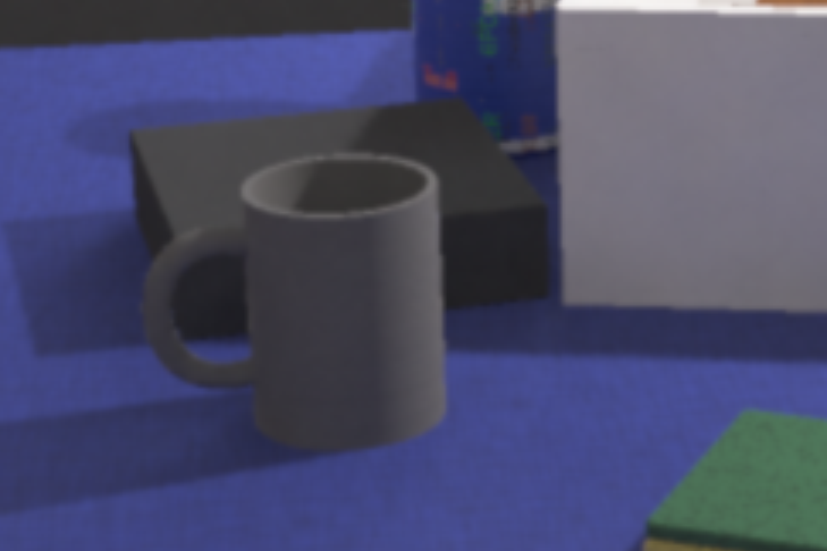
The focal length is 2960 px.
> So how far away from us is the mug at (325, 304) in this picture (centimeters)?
100.3 cm
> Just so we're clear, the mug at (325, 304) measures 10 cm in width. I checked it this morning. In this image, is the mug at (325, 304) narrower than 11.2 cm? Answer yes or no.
yes
